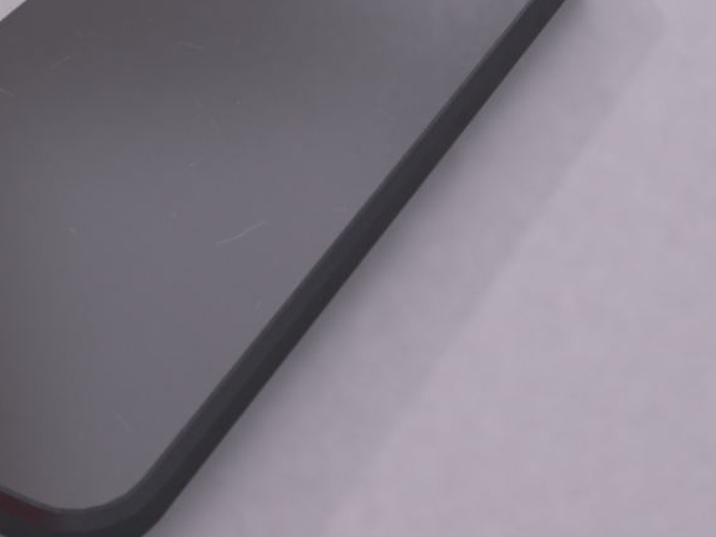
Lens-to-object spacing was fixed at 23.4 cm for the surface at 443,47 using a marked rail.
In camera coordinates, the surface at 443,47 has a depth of 23.4 cm.
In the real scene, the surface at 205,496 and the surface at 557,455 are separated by 3.9 cm, point to point.
